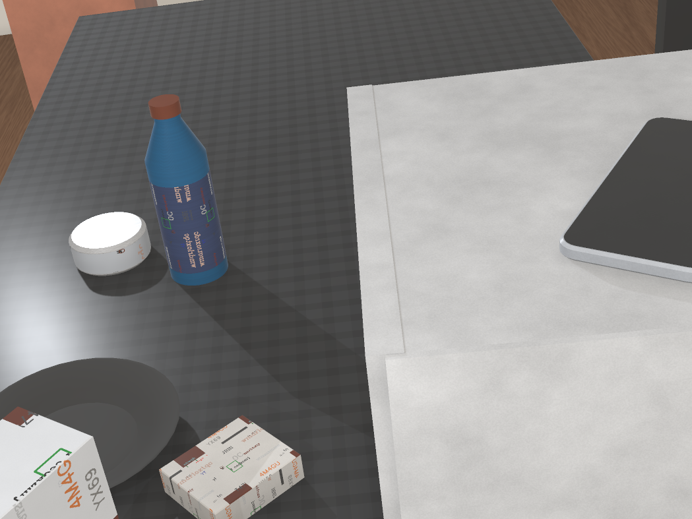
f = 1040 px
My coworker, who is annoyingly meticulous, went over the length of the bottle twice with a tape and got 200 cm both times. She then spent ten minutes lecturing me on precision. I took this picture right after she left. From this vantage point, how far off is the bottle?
roughly 1021 mm
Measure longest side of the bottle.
I think there's been a mix-up: it looks like 198 mm, not 200 cm.
